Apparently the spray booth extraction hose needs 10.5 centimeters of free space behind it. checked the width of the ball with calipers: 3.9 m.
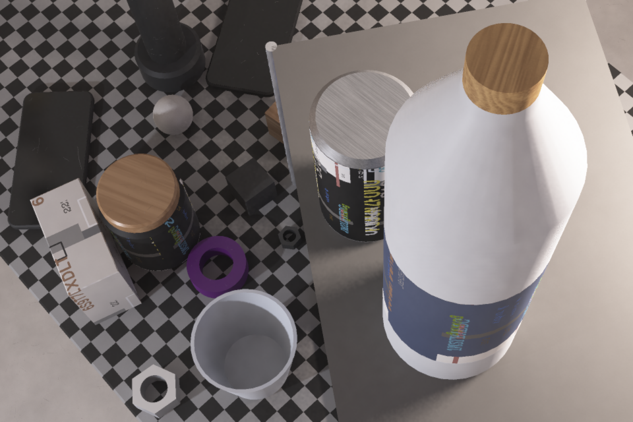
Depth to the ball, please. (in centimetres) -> approximately 94.3 centimeters
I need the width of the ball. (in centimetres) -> It looks closer to 3.9 centimeters, so I'd double-check that 3.9 m.
